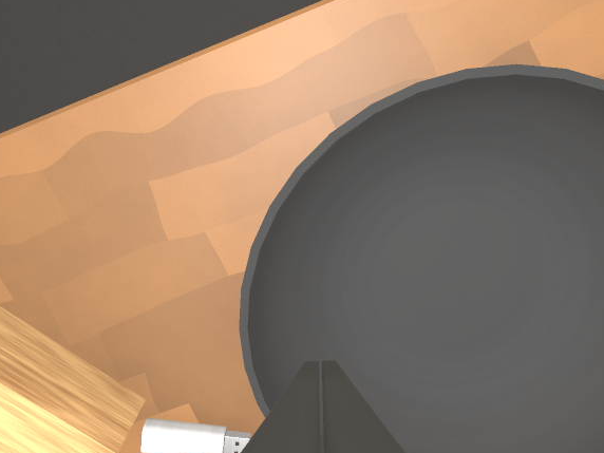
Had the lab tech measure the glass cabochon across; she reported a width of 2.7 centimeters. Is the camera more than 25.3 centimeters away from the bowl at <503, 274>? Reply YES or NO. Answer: NO
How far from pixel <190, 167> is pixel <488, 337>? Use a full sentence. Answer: Going straight from pixel <488, 337> to pixel <190, 167> covers 15.1 centimeters.
